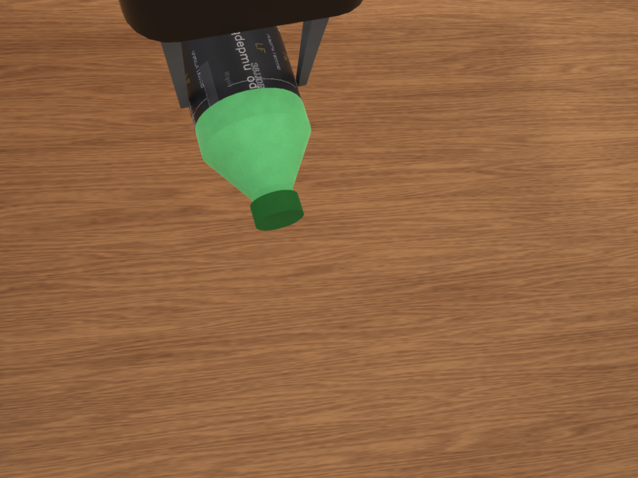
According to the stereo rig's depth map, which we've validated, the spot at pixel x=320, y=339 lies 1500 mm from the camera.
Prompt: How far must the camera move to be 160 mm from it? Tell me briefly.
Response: That would be 1340 mm.

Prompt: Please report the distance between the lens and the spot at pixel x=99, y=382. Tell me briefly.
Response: 1399 mm.

